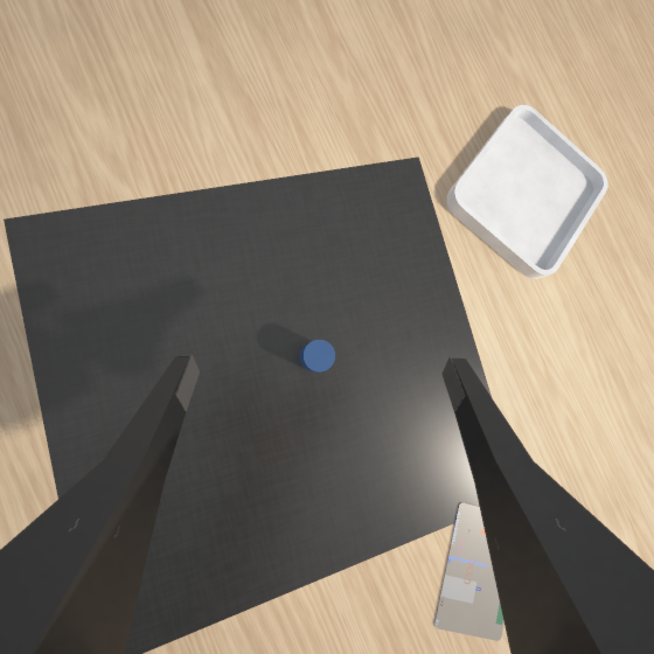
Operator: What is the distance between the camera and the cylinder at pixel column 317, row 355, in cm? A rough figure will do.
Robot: about 20cm
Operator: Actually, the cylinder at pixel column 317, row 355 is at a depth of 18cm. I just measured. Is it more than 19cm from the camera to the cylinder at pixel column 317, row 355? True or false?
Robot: false
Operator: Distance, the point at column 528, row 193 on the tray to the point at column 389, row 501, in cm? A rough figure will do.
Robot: about 25cm
